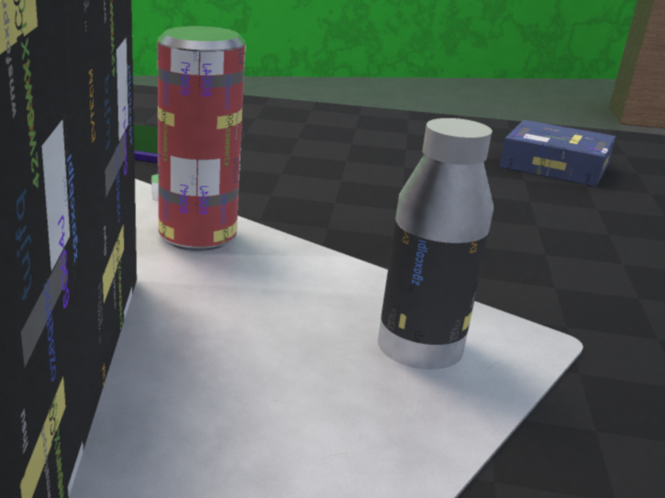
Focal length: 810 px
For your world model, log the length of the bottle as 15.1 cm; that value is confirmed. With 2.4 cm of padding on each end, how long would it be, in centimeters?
Going by the figure you gave, it's 19.9 cm.
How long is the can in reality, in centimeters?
16.5 cm end to end.
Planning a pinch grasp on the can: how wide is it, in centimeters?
6.1 cm
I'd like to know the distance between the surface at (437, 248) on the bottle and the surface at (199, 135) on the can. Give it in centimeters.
20.8 cm
